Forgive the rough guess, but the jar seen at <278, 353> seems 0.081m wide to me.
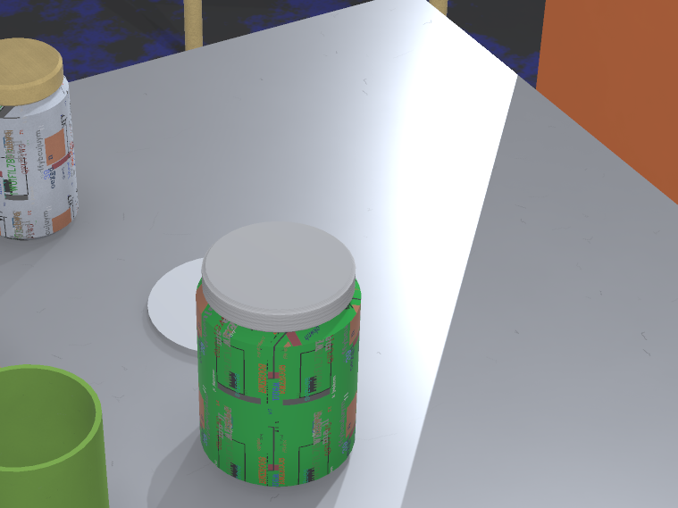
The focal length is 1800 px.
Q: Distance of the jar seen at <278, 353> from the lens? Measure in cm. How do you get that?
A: True size ≈ 8.5 cm
Edge pixels: (197, 353), (358, 353)
Size in pixels = 358 - 197 = 161 px
Distance = focal length * true size / size in pixels = 1800 * 8.5 / 161 = 95.0 cm
